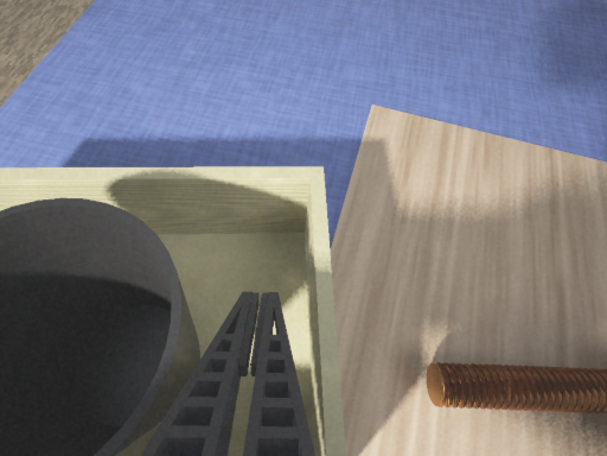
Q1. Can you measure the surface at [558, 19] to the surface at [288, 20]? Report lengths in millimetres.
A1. Measured in 3D, the distance from the surface at [558, 19] to the surface at [288, 20] is 265 mm.

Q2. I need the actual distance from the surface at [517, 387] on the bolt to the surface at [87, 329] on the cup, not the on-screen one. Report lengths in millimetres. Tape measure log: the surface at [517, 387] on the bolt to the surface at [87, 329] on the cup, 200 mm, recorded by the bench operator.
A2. From the surface at [517, 387] on the bolt to the surface at [87, 329] on the cup it is 200 mm.

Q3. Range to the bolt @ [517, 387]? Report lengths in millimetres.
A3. In camera coordinates, the bolt @ [517, 387] has a depth of 149 mm.

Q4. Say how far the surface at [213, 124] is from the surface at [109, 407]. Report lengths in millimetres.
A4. Measured in 3D, the distance from the surface at [213, 124] to the surface at [109, 407] is 182 mm.

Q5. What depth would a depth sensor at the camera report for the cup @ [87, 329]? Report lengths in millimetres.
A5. Measured from the camera, the cup @ [87, 329] is 165 mm away.

